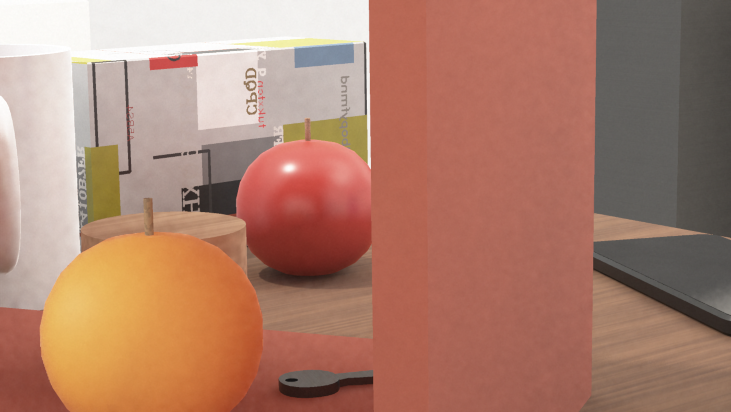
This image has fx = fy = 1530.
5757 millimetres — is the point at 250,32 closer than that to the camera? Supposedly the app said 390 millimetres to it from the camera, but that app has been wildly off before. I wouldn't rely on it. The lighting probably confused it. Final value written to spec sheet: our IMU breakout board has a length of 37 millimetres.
yep
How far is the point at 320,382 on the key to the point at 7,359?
Approximately 114 millimetres.
